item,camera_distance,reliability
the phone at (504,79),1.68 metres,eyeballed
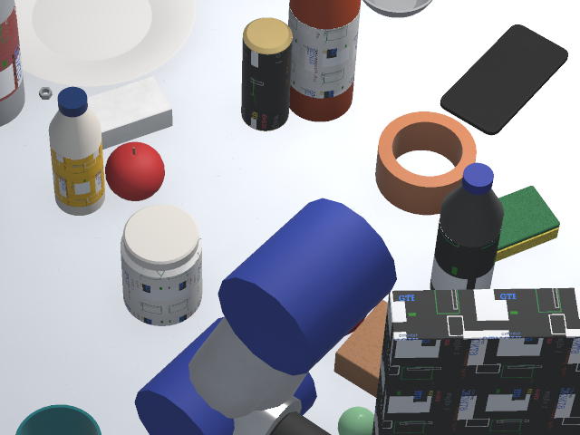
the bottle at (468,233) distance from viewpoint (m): 2
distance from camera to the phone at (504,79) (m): 2.29
